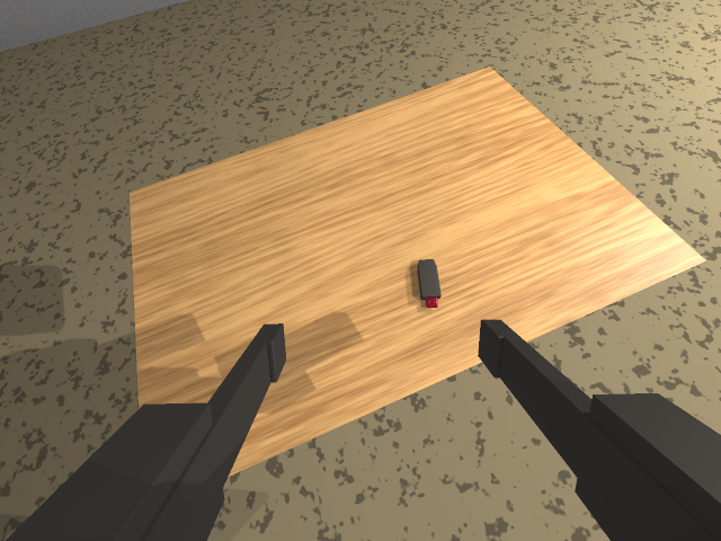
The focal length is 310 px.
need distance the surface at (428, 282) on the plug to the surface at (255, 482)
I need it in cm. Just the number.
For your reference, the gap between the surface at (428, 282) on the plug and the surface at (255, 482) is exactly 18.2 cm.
18.2

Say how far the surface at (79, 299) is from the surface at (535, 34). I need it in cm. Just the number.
59.1

